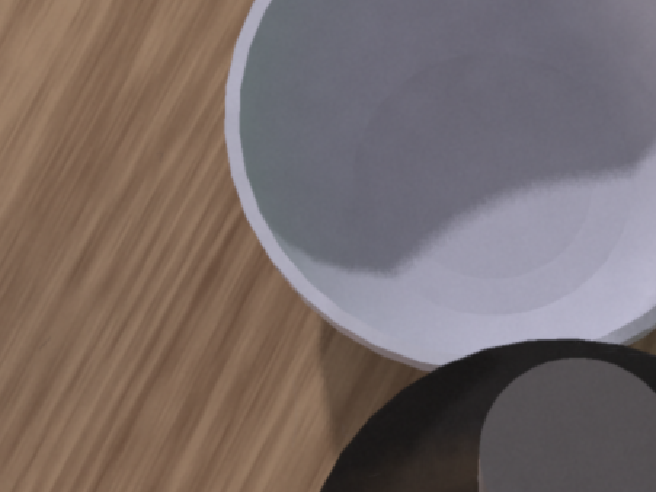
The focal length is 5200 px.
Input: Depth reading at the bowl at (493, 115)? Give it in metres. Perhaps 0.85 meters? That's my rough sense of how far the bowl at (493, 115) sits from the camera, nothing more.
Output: 1.13 meters
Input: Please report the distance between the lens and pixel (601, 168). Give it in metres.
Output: 1.126 meters
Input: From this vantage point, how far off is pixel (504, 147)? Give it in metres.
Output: 1.128 meters
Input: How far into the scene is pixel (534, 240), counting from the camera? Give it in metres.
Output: 1.121 meters
